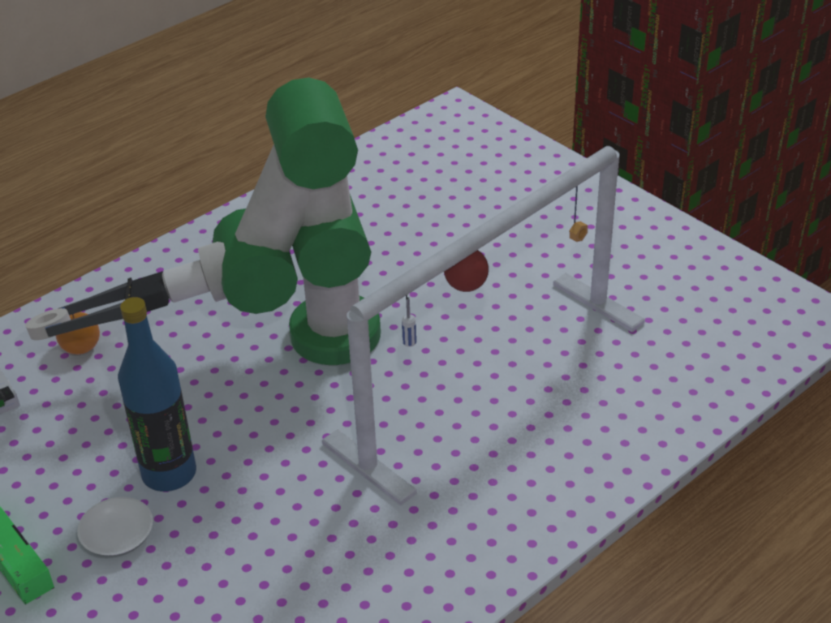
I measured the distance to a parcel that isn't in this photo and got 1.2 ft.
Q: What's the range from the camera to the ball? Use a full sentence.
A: The ball sits 6 ft from the camera.
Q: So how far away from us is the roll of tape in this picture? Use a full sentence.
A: The distance between the lens and the roll of tape is 6 ft.
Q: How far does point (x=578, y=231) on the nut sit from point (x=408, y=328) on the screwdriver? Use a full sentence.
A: As the crow flies, point (x=408, y=328) on the screwdriver to point (x=578, y=231) on the nut is 1 ft.
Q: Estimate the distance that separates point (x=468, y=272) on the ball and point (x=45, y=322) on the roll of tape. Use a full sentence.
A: The segment joining point (x=468, y=272) on the ball and point (x=45, y=322) on the roll of tape has a length of 2 ft.
